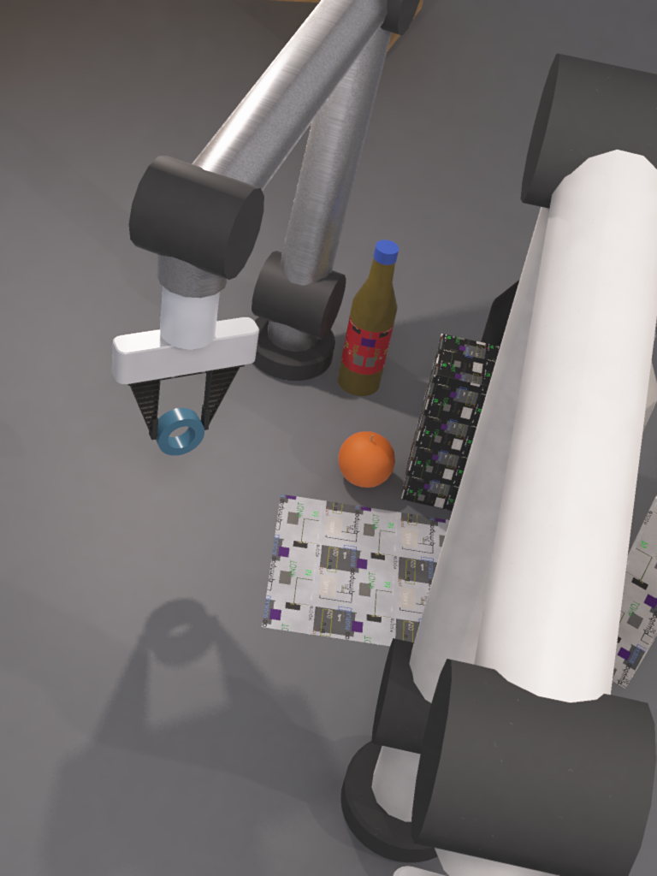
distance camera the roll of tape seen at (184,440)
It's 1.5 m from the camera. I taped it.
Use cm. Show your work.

Distance from the camera = 150.0 cm, as given
Answer: 150.0 cm
